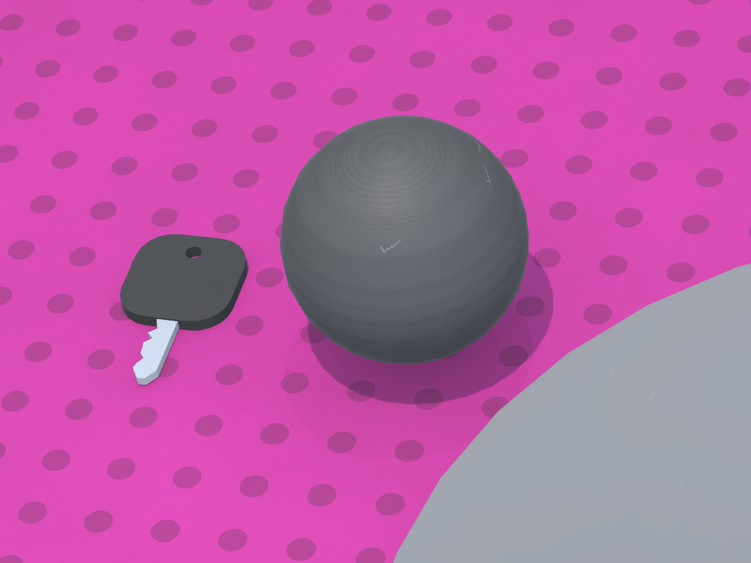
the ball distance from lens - 767 millimetres
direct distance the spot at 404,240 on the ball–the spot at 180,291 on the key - 82 millimetres
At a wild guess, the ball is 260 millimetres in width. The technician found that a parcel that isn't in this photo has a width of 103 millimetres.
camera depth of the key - 831 millimetres
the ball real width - 56 millimetres
